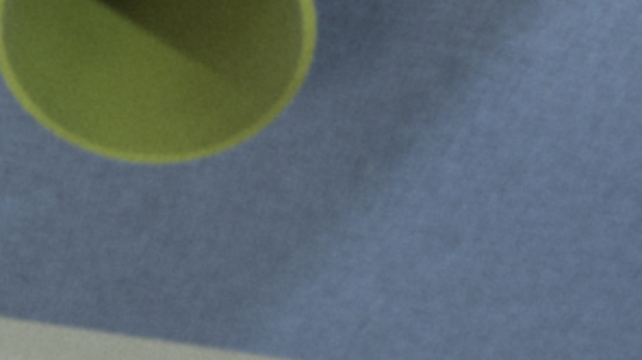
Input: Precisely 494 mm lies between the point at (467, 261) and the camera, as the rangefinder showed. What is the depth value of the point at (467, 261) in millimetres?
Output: 494 mm
